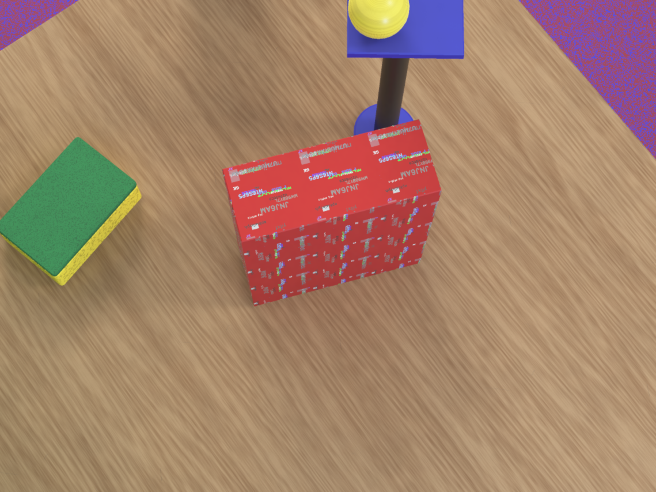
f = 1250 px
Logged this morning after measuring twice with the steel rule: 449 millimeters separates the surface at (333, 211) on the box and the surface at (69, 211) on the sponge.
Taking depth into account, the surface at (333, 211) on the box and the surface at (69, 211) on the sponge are 449 millimeters apart.
